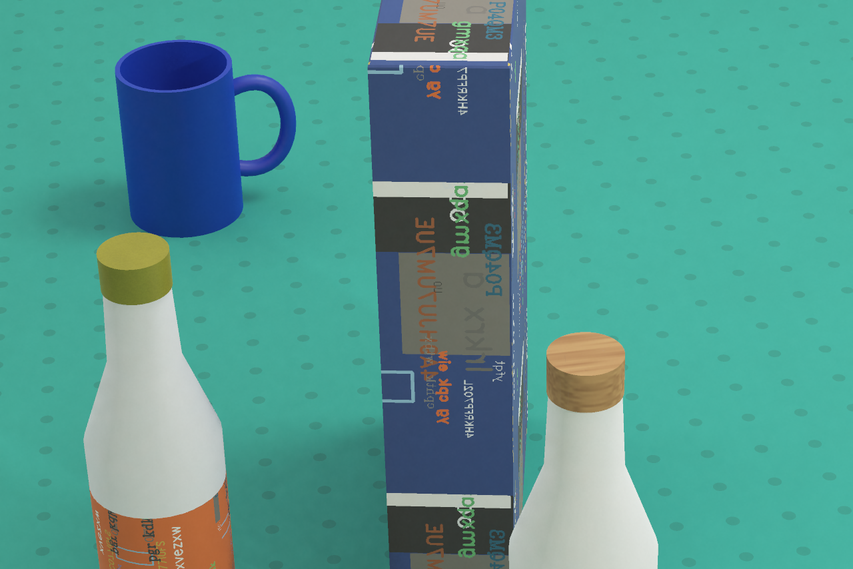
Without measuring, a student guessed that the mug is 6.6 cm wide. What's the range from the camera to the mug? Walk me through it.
Physical size ≈ 10.7 cm
Edge pixels: (122, 145), (295, 126)
Size in the image = √((295 - 122)² + (145 - 126)²) = 174 px
Focal length ≈ 2320 px
Depth = focal length · physical size / size in the image = 2320 · 10.7 / 174 = 142.7 cm
